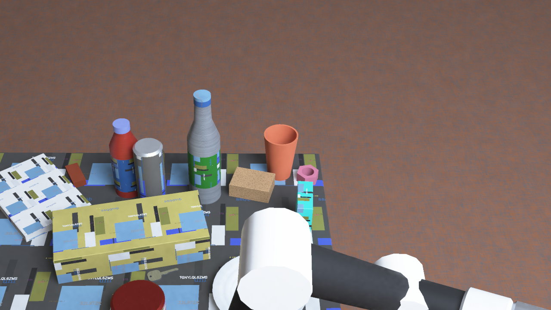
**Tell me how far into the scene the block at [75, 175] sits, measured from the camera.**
Its depth is about 135.4 centimeters.

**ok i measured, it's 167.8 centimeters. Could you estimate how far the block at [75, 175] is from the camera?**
167.8 centimeters, going by the figure you gave.

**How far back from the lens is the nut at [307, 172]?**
That's 172.8 centimeters.

